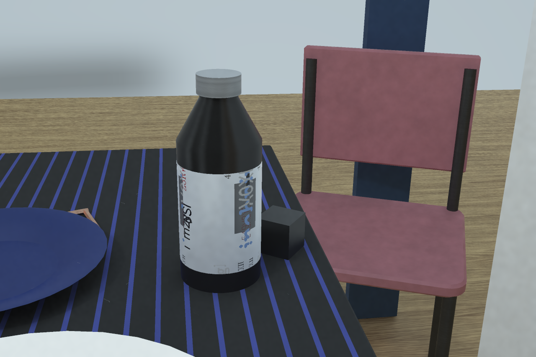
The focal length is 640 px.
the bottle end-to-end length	15.3 centimetres.
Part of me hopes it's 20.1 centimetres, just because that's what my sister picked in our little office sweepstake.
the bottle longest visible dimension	15.3 centimetres.
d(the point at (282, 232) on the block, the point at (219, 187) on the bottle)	8.8 centimetres.
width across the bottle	5.7 centimetres.
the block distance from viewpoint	48.2 centimetres.
